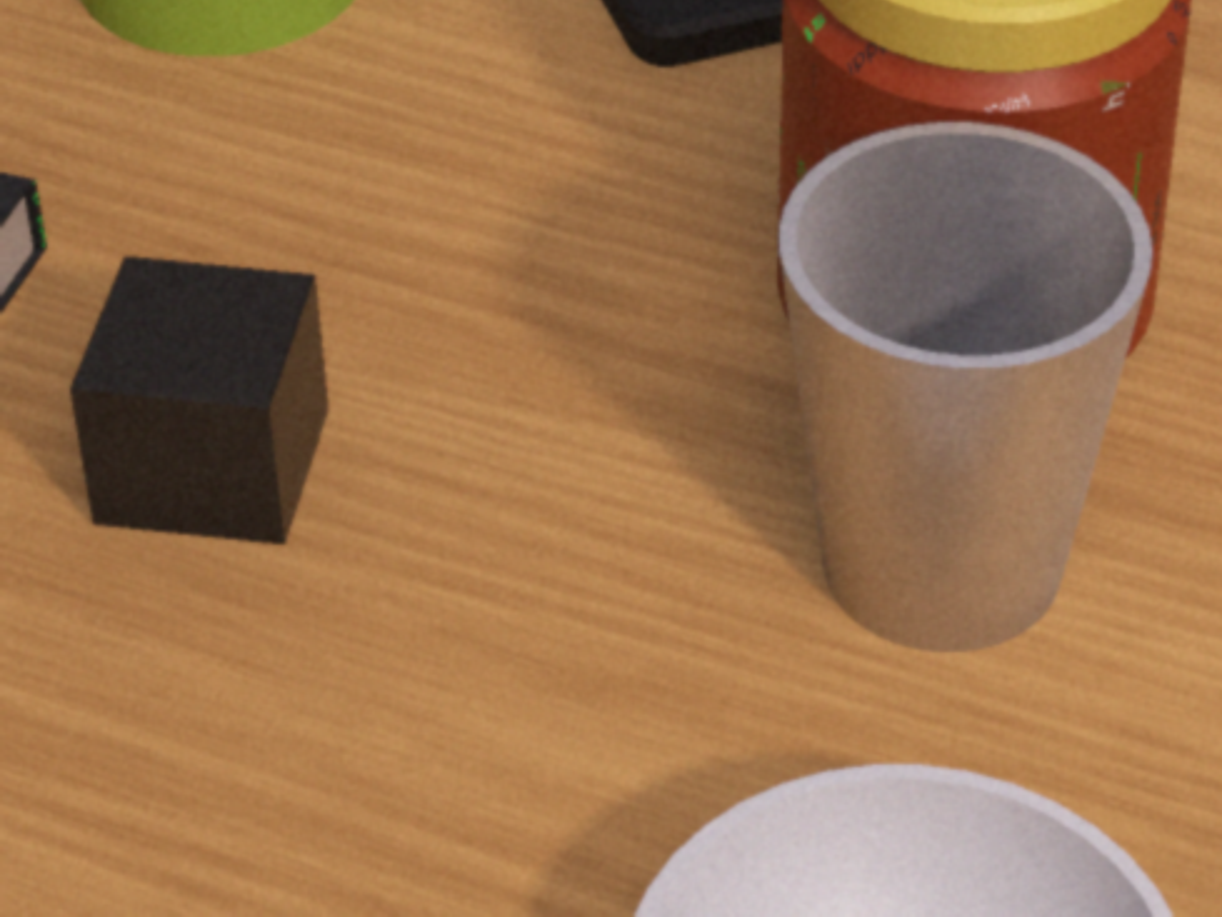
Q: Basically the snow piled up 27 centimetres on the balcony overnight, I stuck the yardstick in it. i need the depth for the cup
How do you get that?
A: Real size ≈ 5.8 cm
Endpoints: (794, 340), (1103, 428)
Size in pixels = √((1103 - 794)² + (428 - 340)²) = 321 px
Focal length ≈ 3430 px
Depth = focal length · real size / size in pixels = 3430 · 5.8 / 321 = 62.0 cm
